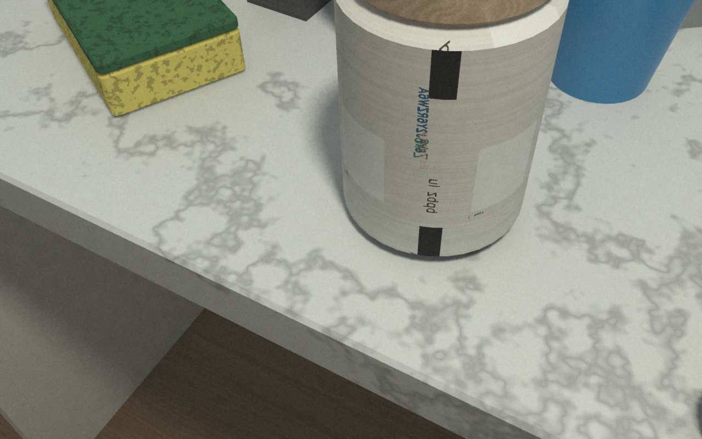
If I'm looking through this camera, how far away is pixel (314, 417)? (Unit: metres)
0.935 metres

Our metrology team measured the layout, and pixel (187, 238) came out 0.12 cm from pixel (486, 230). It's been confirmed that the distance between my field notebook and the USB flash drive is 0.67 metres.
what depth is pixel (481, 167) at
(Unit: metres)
0.236 metres

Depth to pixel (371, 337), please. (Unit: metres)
0.252 metres

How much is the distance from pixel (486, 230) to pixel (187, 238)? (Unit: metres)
I think there's been a mix-up: it looks like 0.123 metres, not 0.12 cm.

